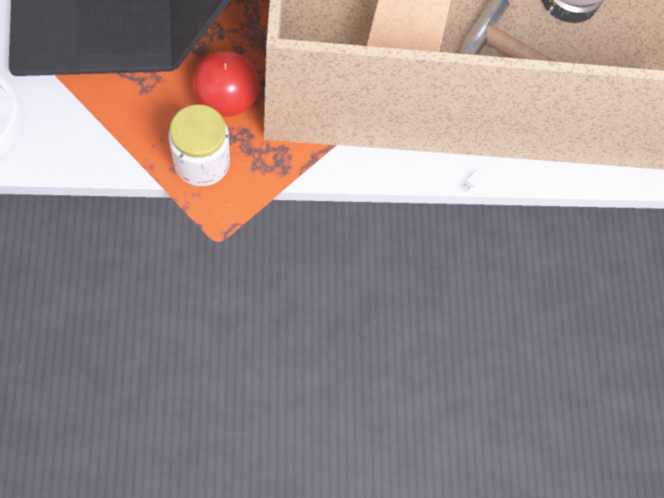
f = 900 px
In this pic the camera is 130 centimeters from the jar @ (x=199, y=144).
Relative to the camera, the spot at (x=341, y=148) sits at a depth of 144.8 centimeters.
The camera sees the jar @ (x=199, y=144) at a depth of 130 centimeters.
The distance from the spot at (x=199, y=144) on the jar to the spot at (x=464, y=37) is 52.1 centimeters.
